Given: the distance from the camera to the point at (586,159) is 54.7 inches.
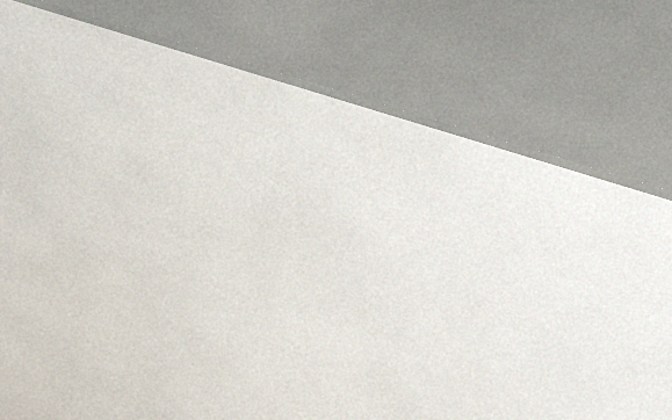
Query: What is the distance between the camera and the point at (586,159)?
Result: 54.7 inches.
